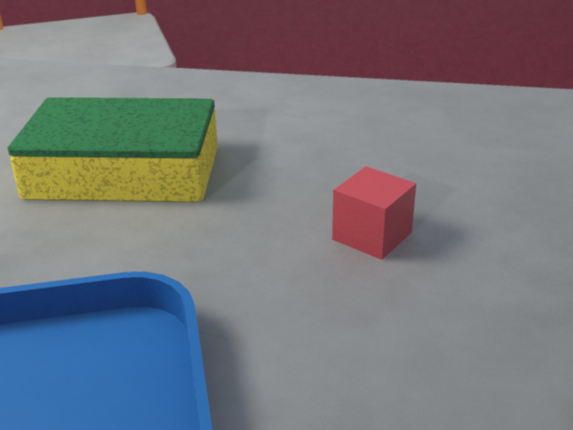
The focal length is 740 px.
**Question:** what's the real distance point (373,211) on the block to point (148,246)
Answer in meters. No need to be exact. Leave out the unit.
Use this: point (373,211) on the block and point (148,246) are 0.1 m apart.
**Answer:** 0.1

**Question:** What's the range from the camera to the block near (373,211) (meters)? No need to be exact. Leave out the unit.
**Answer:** 0.31

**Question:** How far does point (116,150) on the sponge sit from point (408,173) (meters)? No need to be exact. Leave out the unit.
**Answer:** 0.15

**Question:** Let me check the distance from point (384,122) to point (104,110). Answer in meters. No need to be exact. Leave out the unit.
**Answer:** 0.16

